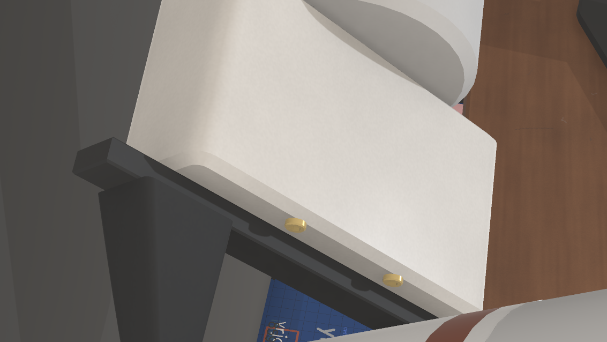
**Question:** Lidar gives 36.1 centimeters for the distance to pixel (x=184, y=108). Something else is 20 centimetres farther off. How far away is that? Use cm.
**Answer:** 56.1 centimetres

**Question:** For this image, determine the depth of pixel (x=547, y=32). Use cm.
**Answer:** Approx. 104.9 centimetres

